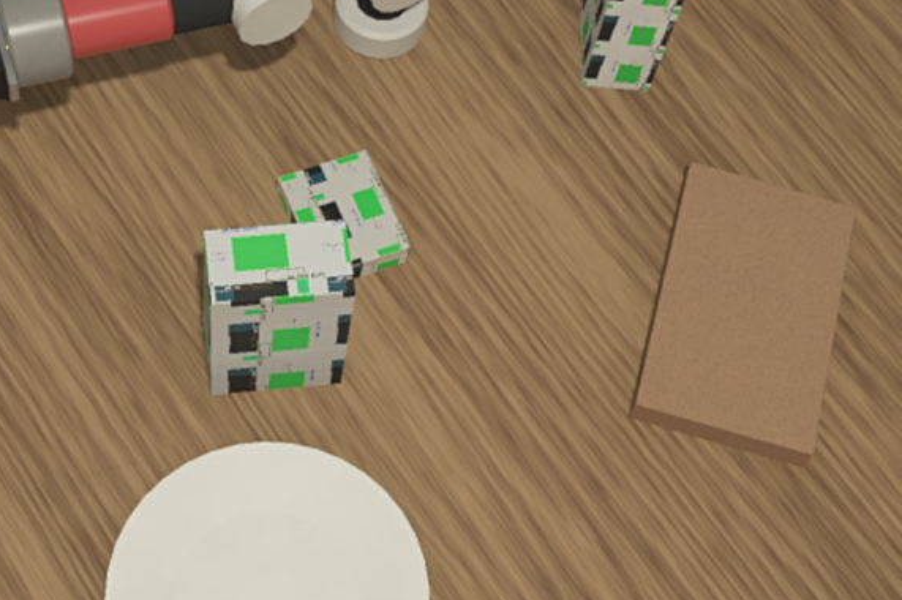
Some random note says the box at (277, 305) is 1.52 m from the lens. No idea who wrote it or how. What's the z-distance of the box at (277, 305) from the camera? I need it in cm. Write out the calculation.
Physical span ≈ 10.2 cm
Edge pixels: (204, 313), (352, 301)
Span in pixels = sqrt((352 - 204)^2 + (313 - 301)^2) = 148 px
Focal length ≈ 1850 px
Distance = focal length * physical span / span in pixels = 1850 * 10.2 / 148 = 127.5 cm
